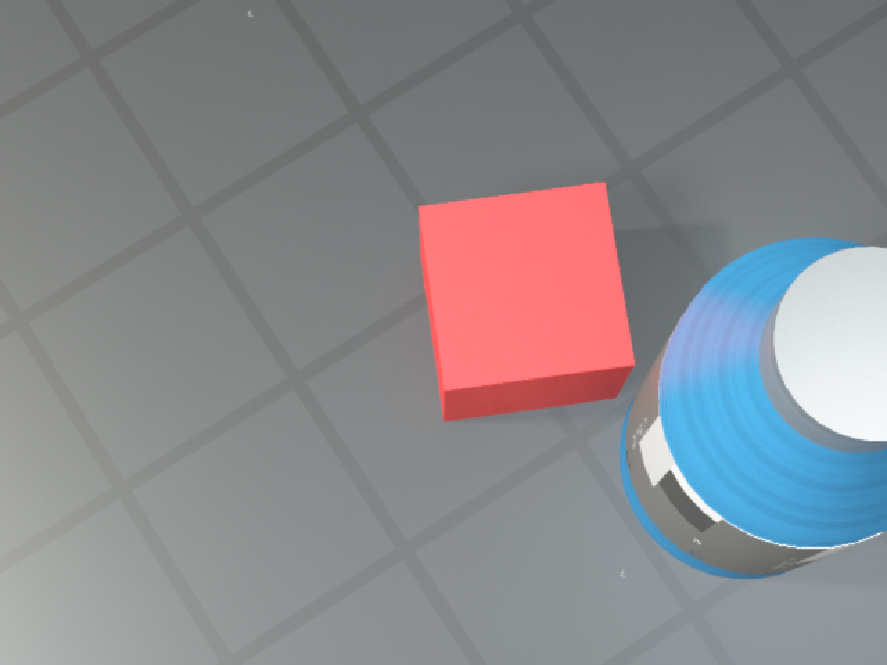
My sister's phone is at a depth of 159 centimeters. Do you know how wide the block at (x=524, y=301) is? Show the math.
Depth ~ 35.4 cm
Edge pixels: (430, 314), (621, 288)
Size in the image = sqrt((621 - 430)**2 + (314 - 288)**2) = 193 px
Focal length ~ 1780 px
True size = depth * size in the image / focal length = 35.4 * 193 / 1780 = 3.8 cm
